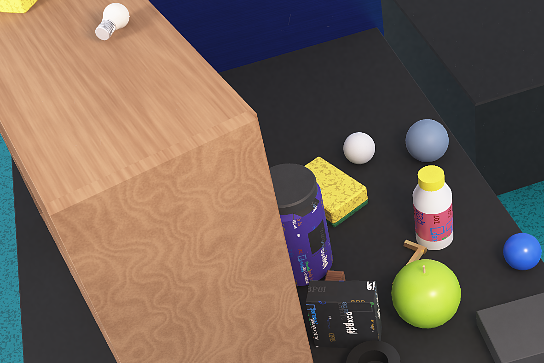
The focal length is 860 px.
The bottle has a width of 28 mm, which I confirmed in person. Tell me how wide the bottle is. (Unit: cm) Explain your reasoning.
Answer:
Physical size = 2.8 cm (your figure)
Answer: 2.8 cm
